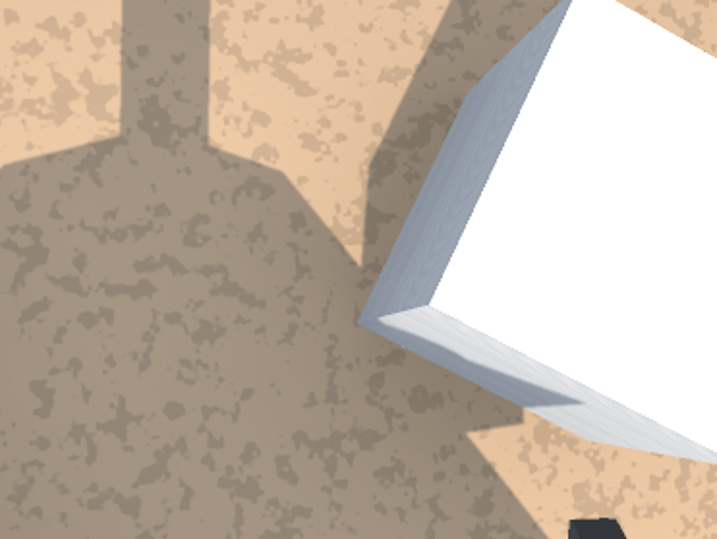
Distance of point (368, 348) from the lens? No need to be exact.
18 centimetres.
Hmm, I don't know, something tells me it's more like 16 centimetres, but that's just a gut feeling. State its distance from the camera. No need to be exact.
18 centimetres.
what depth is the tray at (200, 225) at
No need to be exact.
17 centimetres.
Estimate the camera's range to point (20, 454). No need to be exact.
16 centimetres.
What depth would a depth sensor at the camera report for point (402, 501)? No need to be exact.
18 centimetres.
